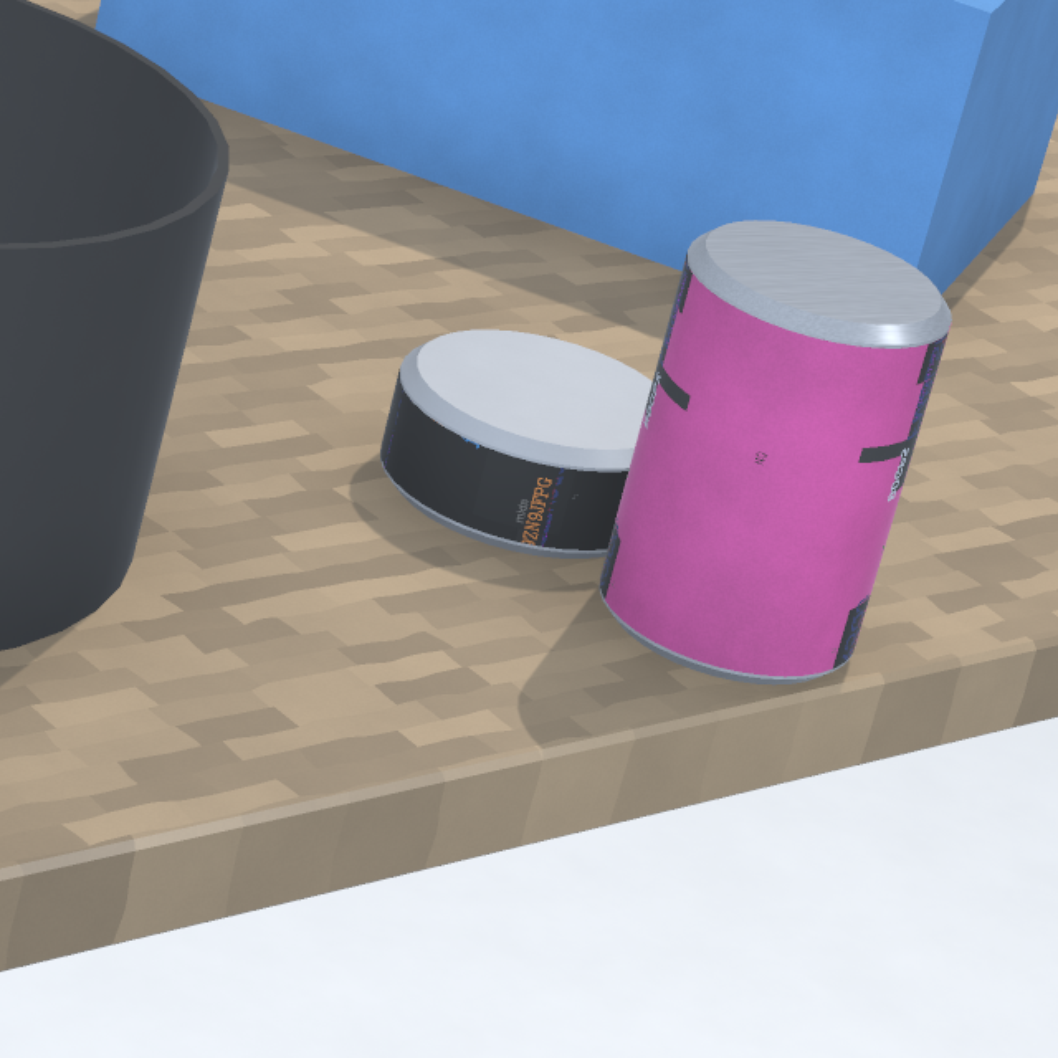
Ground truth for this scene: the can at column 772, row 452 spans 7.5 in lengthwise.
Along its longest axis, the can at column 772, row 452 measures 7.5 in.
